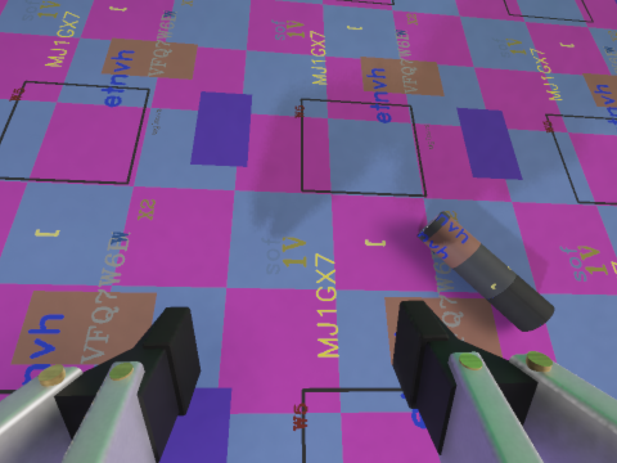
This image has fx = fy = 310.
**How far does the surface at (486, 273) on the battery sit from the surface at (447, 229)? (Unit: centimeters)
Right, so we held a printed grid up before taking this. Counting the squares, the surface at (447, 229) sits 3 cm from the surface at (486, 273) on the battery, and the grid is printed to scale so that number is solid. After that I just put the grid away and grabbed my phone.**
3 centimeters.

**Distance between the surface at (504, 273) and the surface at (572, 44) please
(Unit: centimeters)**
~25.2 centimeters.

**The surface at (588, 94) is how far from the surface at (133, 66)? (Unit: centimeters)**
~35.4 centimeters.

